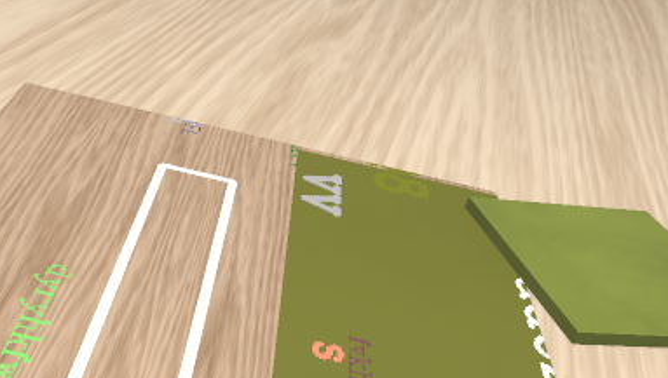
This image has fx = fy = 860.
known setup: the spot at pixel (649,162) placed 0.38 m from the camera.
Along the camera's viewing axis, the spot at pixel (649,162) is 0.38 m out.
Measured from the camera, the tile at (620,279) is 0.274 m away.
